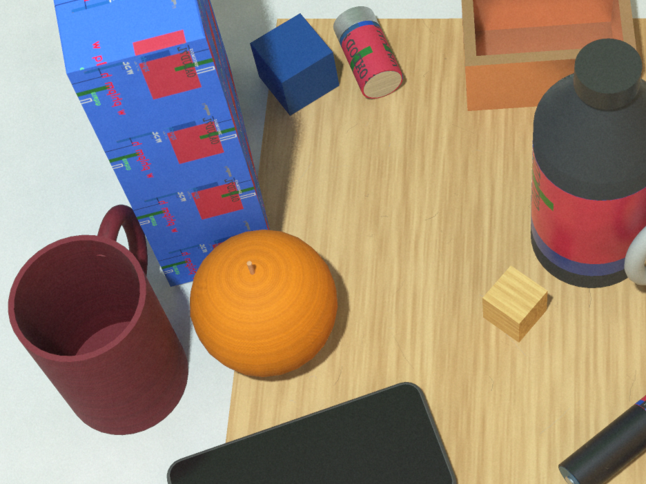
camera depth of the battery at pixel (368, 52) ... 818 millimetres
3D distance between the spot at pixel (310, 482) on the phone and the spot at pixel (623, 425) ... 161 millimetres
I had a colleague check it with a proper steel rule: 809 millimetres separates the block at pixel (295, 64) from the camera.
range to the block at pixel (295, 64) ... 809 millimetres
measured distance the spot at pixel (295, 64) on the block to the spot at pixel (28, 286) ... 210 millimetres
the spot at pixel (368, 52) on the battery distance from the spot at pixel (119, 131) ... 213 millimetres
